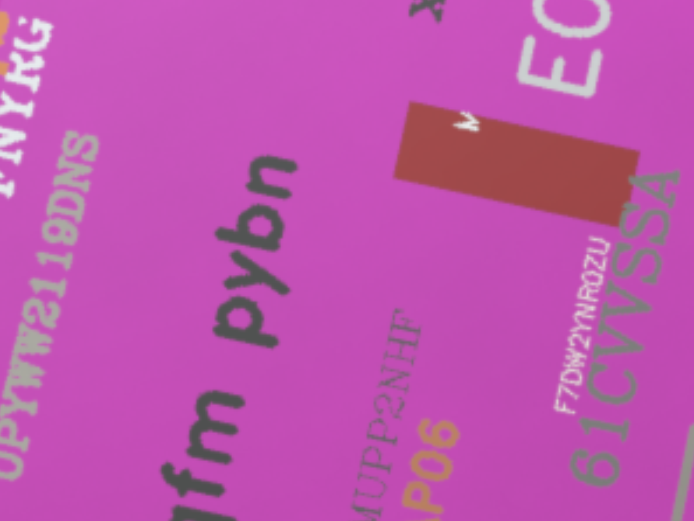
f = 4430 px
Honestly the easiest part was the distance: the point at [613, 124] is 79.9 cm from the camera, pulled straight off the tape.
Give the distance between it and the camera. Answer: The depth is 79.9 cm.
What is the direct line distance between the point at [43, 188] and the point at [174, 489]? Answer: It comes to 6 cm.
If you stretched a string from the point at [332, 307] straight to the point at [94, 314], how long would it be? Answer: 4.2 cm
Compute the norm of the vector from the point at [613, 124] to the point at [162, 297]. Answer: Straight line: 8.7 cm.
